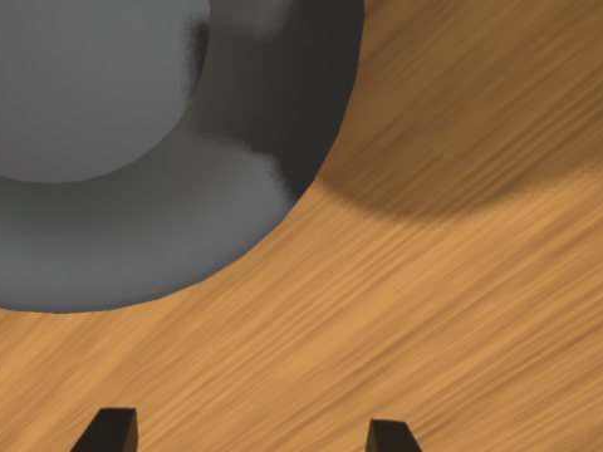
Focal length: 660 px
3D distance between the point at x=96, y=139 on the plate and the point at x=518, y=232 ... 11.5 cm.
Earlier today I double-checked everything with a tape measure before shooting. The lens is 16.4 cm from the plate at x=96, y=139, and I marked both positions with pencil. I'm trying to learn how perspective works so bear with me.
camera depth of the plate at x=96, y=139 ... 16.4 cm.
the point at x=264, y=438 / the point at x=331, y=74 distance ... 12.9 cm.
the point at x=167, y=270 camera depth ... 17.2 cm.
